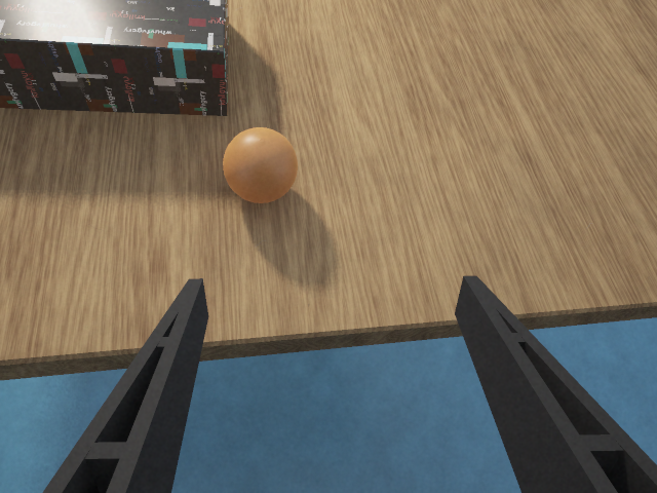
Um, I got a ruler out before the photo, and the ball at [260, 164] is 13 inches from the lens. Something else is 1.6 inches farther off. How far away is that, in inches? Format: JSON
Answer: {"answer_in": 14.6}
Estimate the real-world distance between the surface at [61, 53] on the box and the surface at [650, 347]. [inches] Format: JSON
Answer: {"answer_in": 74.6}
